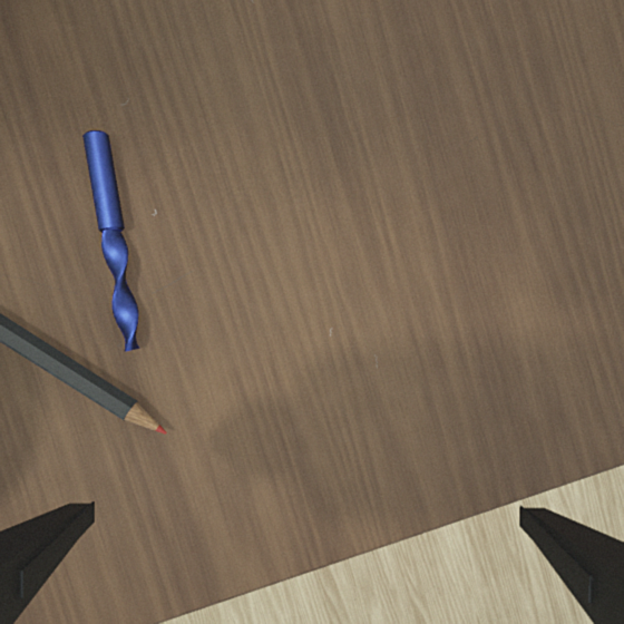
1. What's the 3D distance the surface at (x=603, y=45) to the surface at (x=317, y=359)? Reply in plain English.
Estimated: 16.3 cm.
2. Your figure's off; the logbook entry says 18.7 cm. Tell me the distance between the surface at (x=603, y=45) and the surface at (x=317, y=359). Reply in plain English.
It comes to 18.7 cm.
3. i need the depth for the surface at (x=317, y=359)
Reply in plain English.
The depth is 20.3 cm.
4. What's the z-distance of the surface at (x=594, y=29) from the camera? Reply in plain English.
It's 21 cm away.
